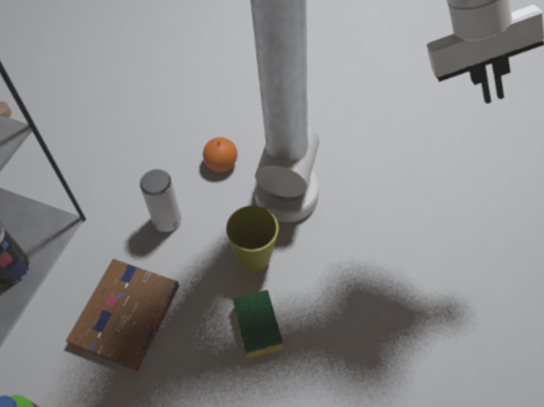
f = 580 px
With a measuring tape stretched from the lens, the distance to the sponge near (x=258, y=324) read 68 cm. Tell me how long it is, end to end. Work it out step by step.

Distance from the camera = 68.0 cm (from the question)
Edges: (250, 294), (265, 353)
Span in the image = sqrt((265 - 250)**2 + (353 - 294)**2) = 61 px
Physical span = distance from the camera * span in the image / focal length = 68.0 * 61 / 580 = 7.2 cm
